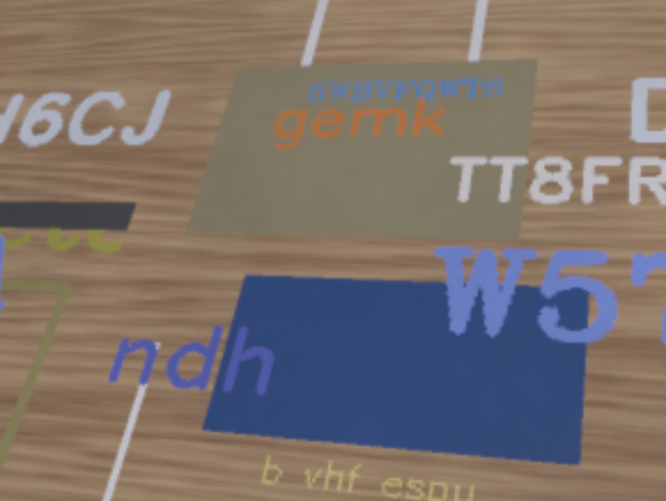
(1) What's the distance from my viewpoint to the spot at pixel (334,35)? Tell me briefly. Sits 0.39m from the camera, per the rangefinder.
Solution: Using the given value, 0.39m.
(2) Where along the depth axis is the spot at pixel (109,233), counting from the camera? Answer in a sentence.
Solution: That's 0.355m.
